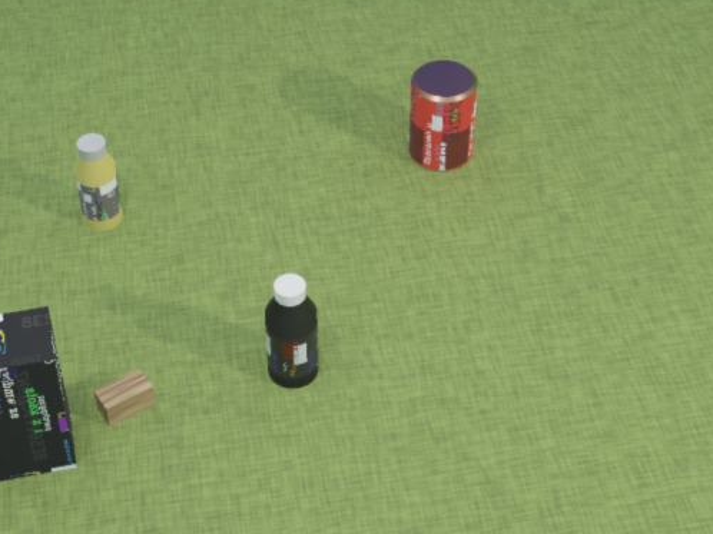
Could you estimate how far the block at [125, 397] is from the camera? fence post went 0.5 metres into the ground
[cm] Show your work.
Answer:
Physical span ≈ 5.6 cm
Opposite edges: (98, 410), (151, 383)
Span in the image = √((151 − 98)² + (410 − 383)²) = 59 px
Focal length ≈ 1490 px
Depth = focal length × physical span ÷ span in the image = 1490 × 5.6 ÷ 59 = 141.4 cm
